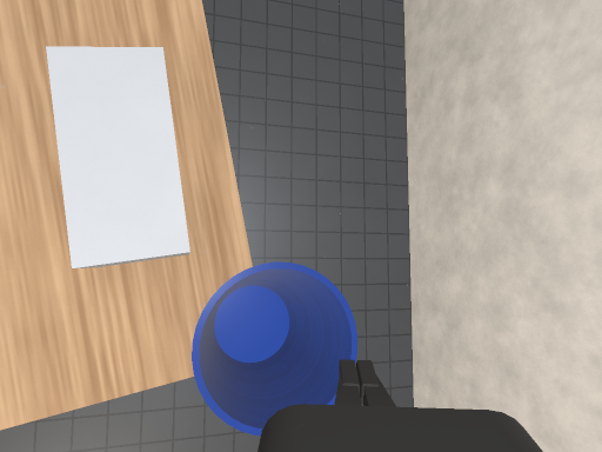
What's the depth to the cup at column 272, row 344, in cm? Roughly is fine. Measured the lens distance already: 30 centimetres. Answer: No need to estimate: it's 30 centimetres.
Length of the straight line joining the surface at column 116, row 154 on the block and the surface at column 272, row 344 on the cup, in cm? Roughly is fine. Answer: I get 17 centimetres.
